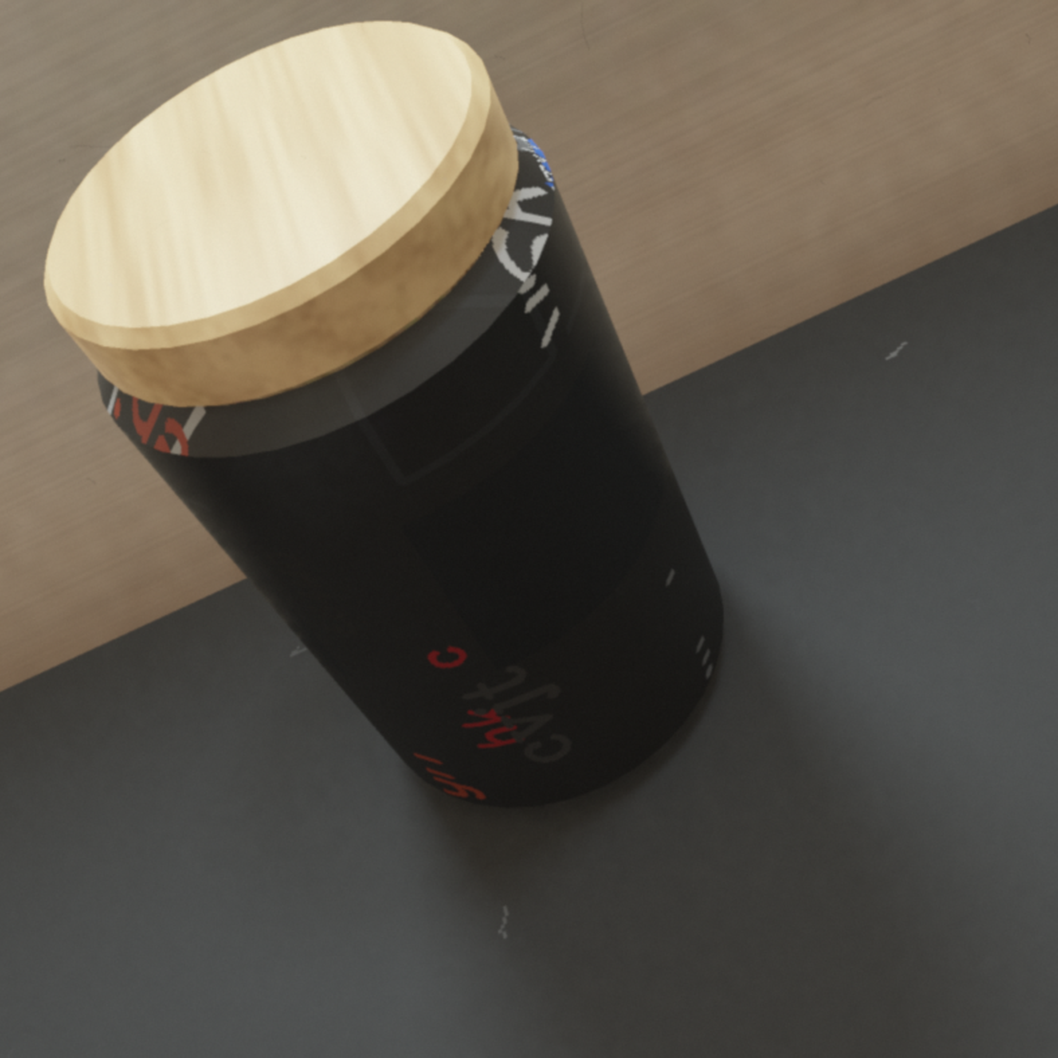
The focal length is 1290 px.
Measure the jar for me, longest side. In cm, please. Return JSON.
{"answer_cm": 14.3}

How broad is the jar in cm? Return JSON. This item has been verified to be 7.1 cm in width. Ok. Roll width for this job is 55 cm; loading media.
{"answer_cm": 7.1}

